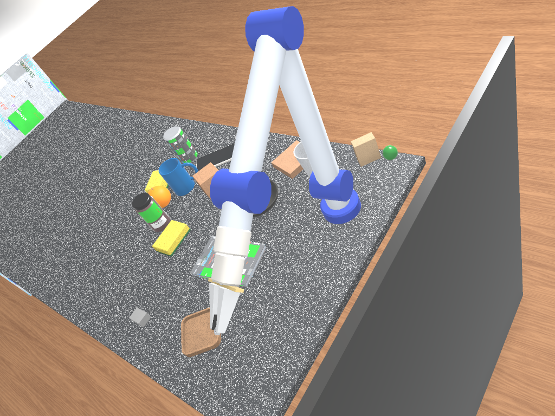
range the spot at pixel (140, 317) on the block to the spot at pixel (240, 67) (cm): 229.5
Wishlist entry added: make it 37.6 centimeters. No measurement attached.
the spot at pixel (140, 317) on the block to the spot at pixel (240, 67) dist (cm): 229.5
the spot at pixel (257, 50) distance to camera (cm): 89.2
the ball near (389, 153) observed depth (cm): 127
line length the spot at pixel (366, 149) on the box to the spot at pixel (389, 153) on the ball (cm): 6.3
